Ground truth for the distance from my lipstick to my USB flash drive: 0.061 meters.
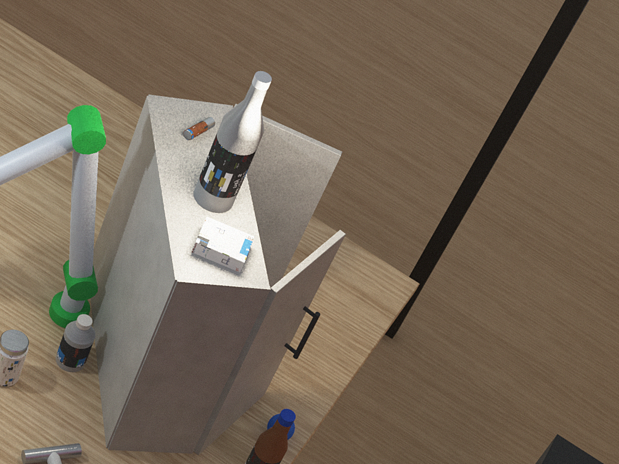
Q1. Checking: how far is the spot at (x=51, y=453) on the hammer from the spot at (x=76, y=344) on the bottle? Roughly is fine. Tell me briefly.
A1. It comes to 0.2 meters.

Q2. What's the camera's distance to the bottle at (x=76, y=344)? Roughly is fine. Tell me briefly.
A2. Looks like 3 meters.

